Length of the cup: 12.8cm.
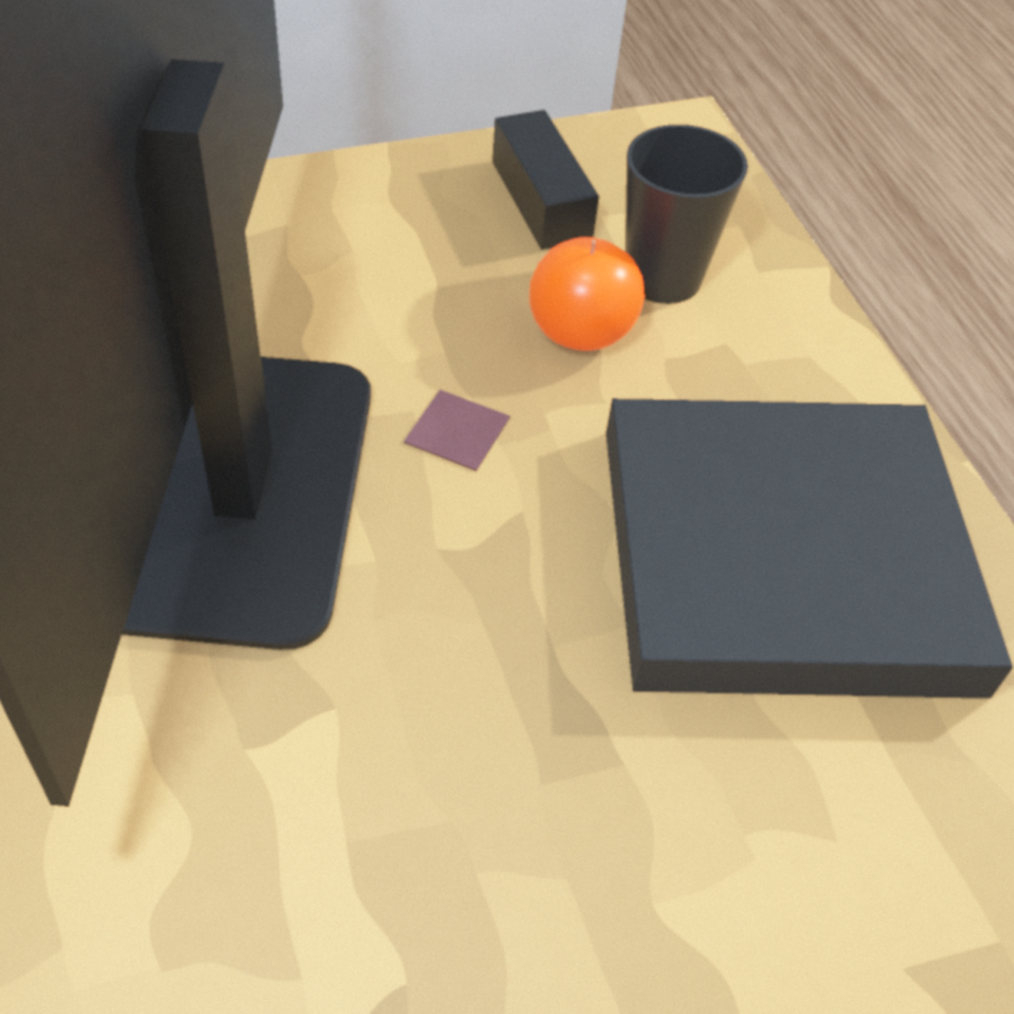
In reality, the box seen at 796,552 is 21.6cm wide.
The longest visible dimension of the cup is 12.8cm.
